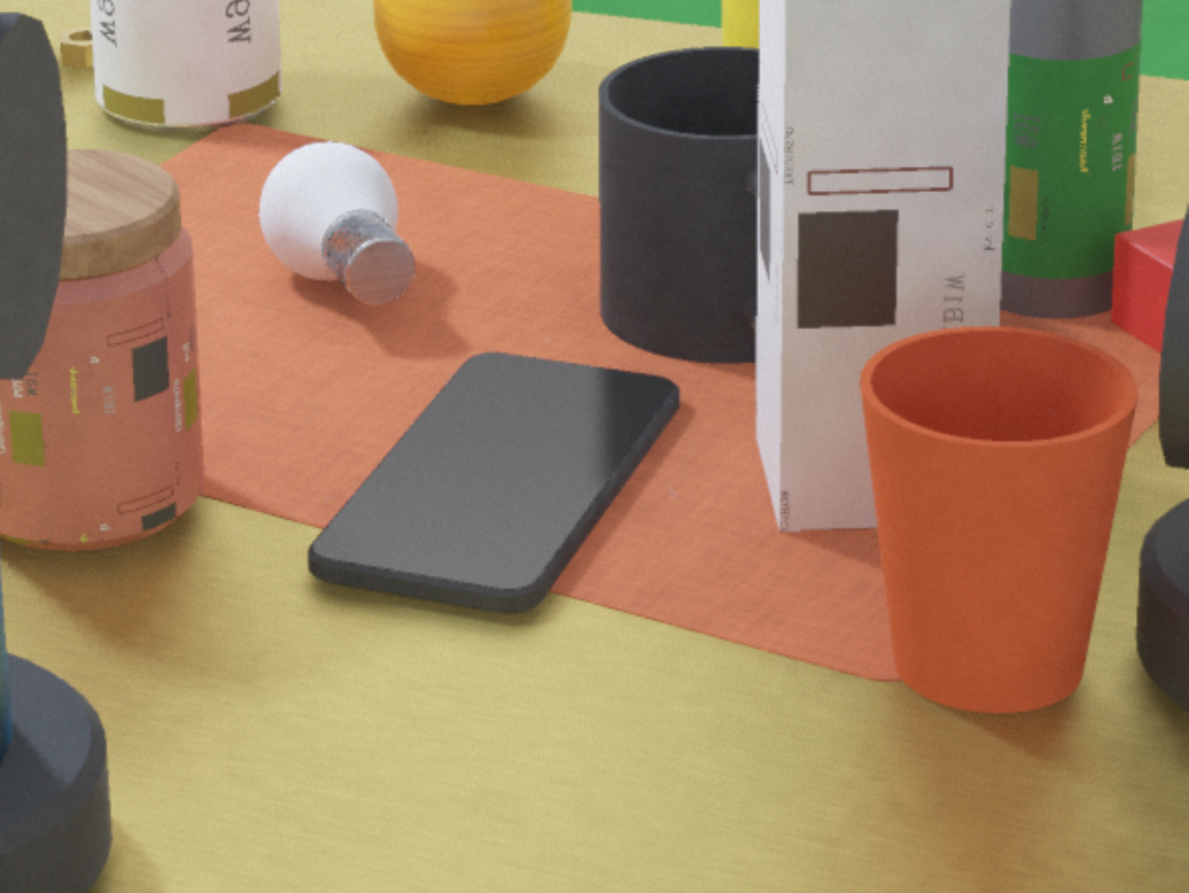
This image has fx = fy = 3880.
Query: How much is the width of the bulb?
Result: Roughly 4.6 centimeters.
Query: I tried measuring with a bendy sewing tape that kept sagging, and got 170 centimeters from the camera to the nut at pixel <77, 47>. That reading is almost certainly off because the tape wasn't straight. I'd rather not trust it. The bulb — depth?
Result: Roughly 133.8 centimeters.
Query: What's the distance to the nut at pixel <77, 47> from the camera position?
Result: Roughly 157.9 centimeters.
